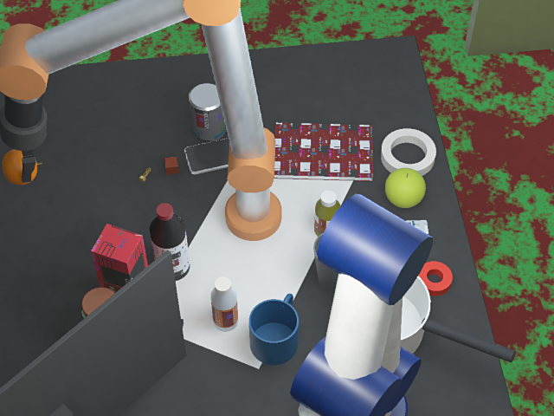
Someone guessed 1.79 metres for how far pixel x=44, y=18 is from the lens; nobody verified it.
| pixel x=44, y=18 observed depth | 3.7 metres |
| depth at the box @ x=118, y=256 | 1.92 metres |
